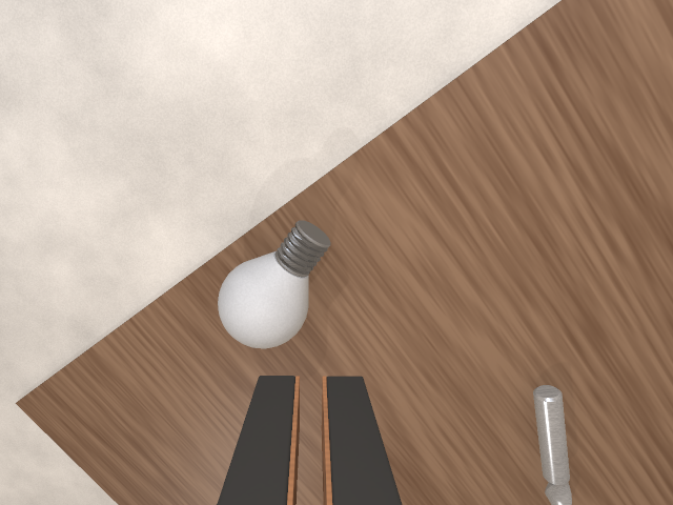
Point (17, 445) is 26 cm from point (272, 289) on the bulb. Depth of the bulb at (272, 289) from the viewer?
~20.2 cm.
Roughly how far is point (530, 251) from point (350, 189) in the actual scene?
~9.3 cm.
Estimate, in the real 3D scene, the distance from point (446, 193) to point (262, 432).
~16.2 cm.
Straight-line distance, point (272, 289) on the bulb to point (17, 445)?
26 cm.
